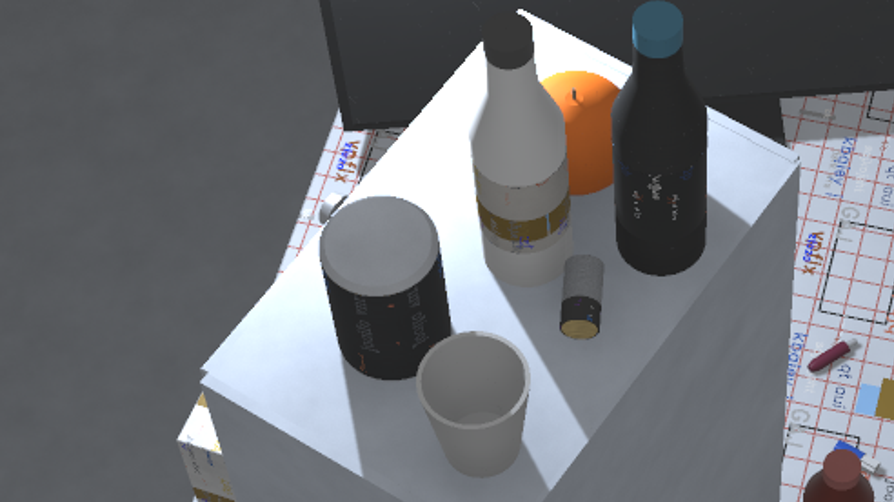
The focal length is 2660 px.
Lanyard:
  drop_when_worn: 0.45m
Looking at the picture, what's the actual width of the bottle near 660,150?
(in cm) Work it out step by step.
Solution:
Depth ~ 164.7 cm
Edge pixels: (613, 138), (705, 138)
Size in pixels = 705 - 613 = 92 px
True size = depth * size in pixels / focal length = 164.7 * 92 / 2660 = 5.7 cm
